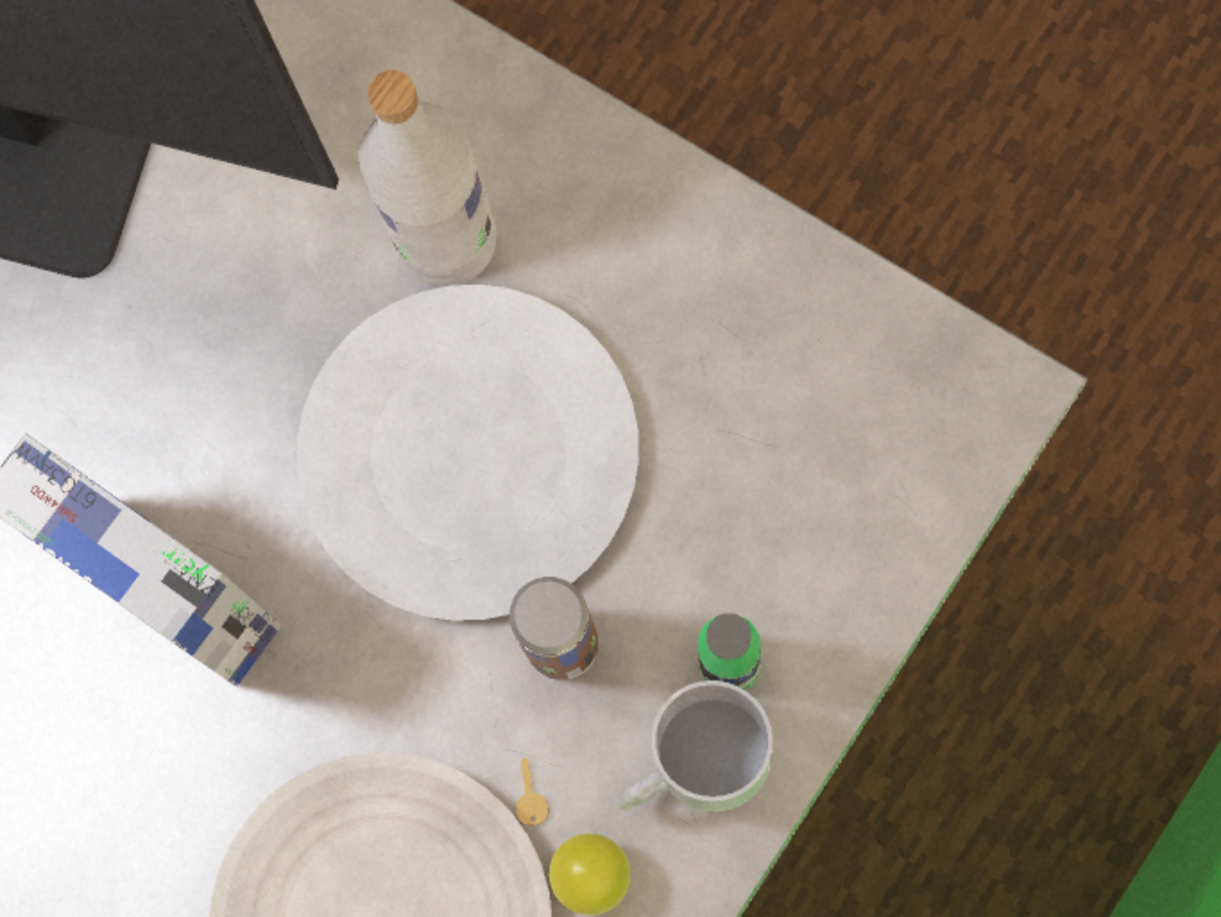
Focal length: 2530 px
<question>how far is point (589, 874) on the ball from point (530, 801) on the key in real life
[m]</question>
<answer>0.09 m</answer>
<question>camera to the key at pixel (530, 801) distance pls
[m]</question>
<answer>1.81 m</answer>
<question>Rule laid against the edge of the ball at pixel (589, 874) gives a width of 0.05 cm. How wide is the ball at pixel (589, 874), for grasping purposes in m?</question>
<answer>Roughly 0.05 m. The 0.05 cm figure must have the wrong number or unit.</answer>
